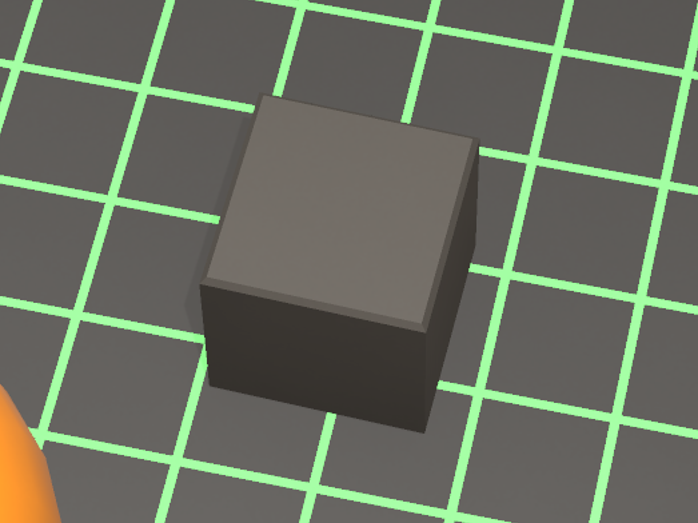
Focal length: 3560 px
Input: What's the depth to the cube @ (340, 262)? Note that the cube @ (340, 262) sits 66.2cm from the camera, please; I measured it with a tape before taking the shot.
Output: 66.2cm
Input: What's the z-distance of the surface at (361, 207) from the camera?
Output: 66.8cm
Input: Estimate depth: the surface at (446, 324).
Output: 68.9cm
